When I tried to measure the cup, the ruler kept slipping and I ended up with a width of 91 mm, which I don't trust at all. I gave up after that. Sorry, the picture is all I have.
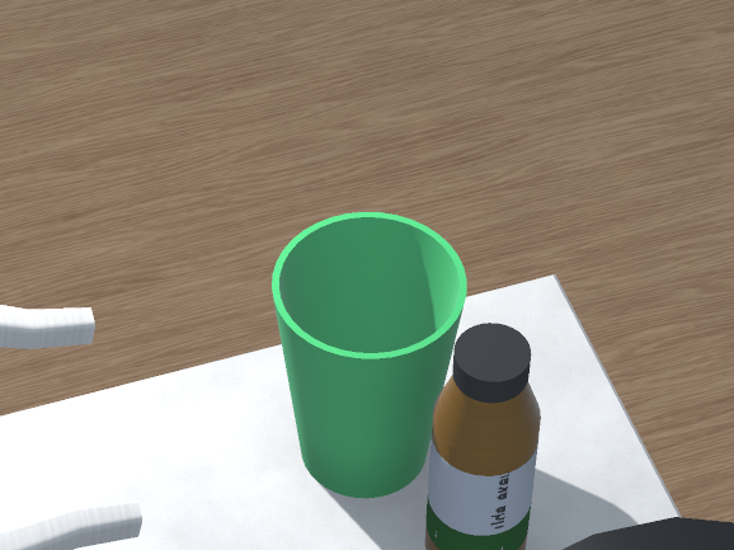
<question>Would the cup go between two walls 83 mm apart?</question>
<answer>yes</answer>
